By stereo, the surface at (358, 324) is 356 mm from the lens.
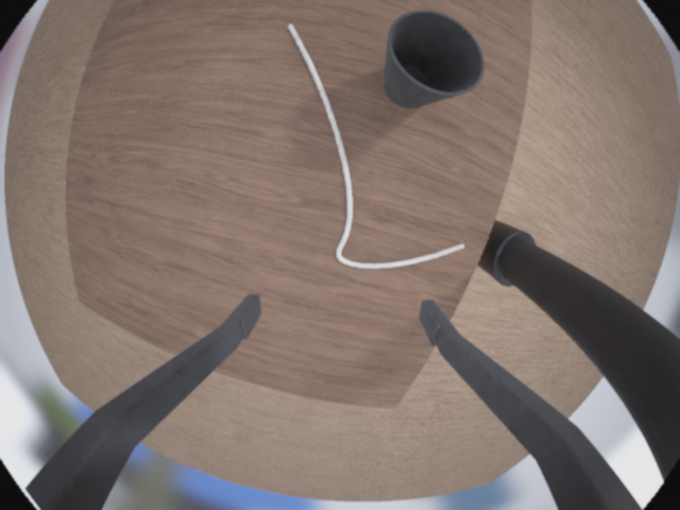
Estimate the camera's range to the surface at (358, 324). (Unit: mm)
356 mm
